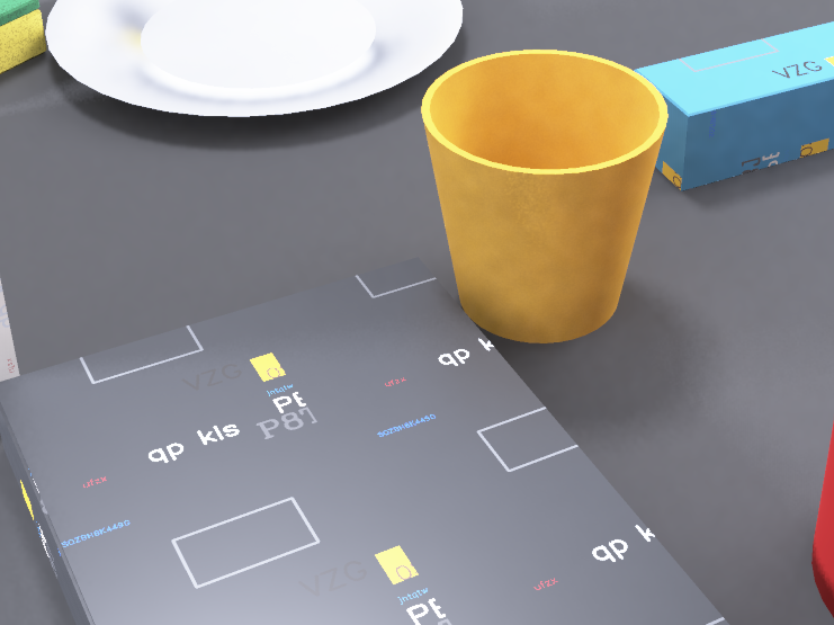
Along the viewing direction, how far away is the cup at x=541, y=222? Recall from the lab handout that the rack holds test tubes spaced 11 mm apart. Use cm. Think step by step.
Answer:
Physical size ≈ 7.9 cm
Opposite edges: (442, 215), (652, 173)
Size in pixels = √((652 - 442)² + (215 - 173)²) = 214 px
Focal length ≈ 1580 px
Depth = focal length × physical size / size in pixels = 1580 × 7.9 / 214 = 58.3 cm
